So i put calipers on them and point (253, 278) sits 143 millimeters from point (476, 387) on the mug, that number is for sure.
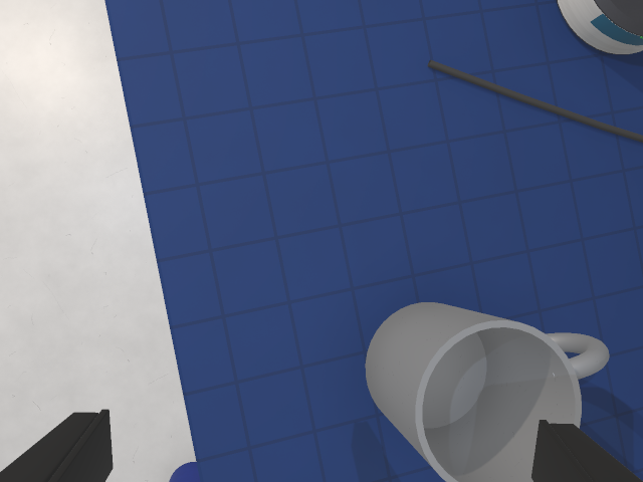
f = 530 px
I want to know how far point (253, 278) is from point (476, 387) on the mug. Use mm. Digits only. 143
